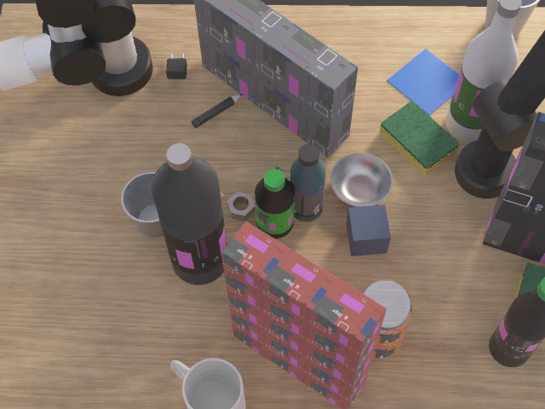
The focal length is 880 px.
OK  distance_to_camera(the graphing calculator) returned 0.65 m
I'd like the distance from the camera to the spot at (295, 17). 1.565 m.
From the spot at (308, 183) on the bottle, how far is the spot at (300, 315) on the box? 0.288 m.
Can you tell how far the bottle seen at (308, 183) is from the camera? 1.27 m.
